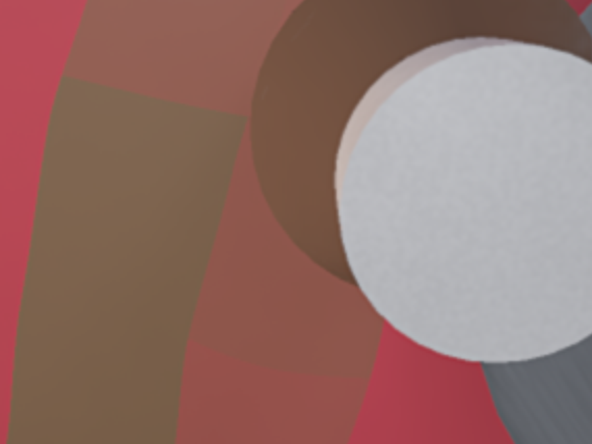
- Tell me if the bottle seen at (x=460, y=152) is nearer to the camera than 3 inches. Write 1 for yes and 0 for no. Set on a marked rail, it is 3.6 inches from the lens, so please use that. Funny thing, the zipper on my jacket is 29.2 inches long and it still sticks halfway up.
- 0
